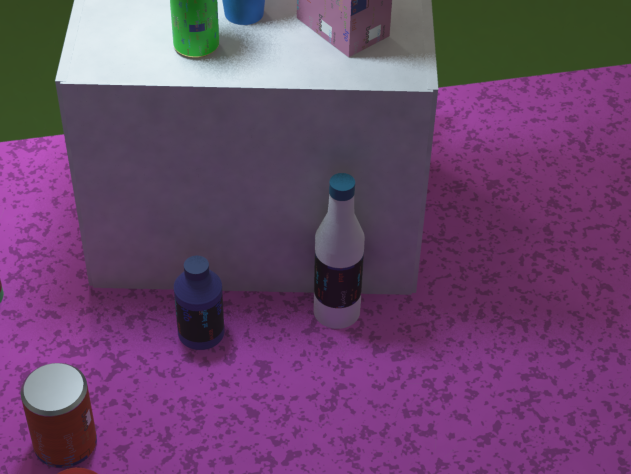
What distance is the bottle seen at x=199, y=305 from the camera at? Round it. 1.6 m.
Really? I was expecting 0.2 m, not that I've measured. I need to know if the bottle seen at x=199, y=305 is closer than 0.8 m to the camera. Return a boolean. False
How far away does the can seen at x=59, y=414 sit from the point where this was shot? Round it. 1.4 m.
